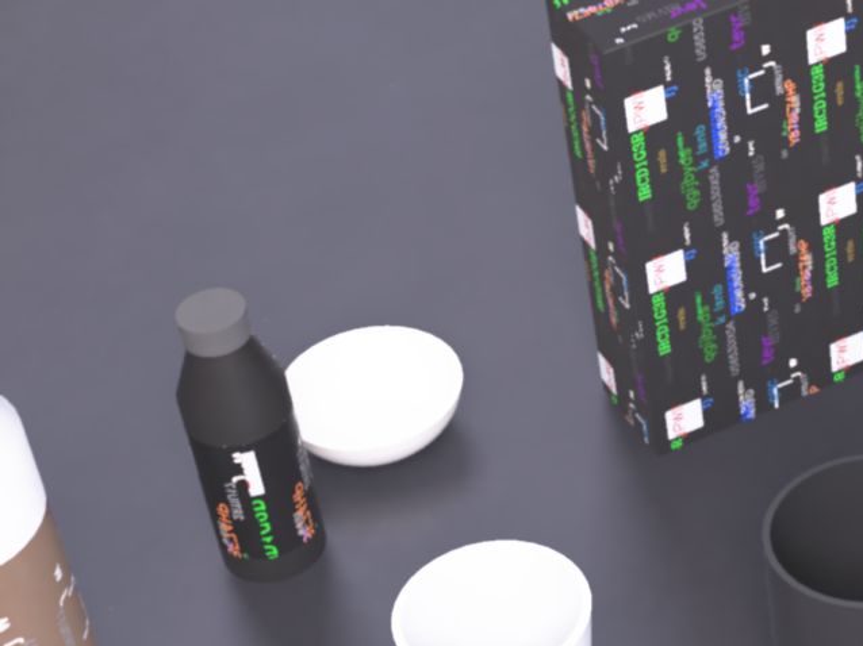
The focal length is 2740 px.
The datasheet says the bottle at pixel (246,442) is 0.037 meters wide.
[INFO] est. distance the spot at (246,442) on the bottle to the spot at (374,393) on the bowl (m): 0.116
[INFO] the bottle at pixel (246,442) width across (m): 0.037
